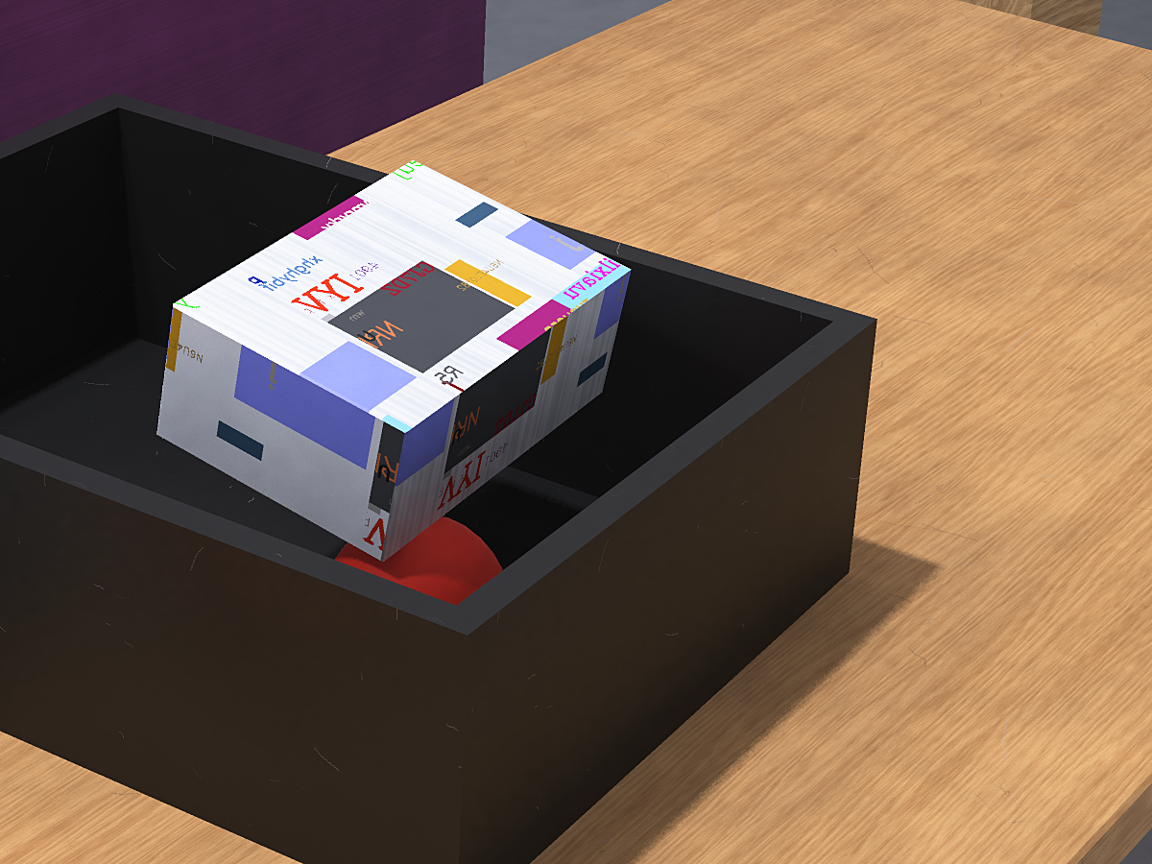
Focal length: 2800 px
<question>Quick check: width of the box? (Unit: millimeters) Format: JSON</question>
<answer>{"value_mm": 141}</answer>
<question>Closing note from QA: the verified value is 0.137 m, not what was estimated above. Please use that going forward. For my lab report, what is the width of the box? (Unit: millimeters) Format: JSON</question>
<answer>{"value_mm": 137}</answer>
